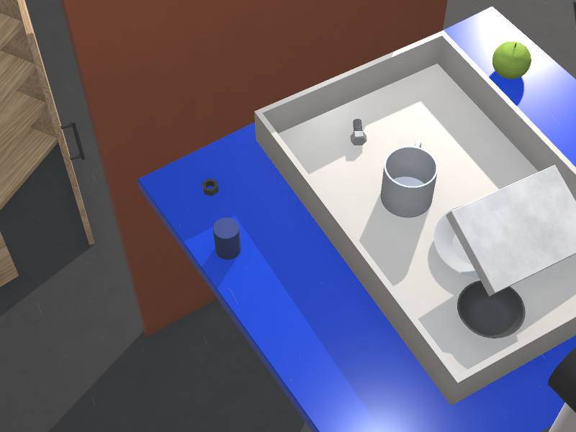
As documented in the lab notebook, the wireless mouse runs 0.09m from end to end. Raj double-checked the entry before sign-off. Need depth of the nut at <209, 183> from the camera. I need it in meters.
1.69m
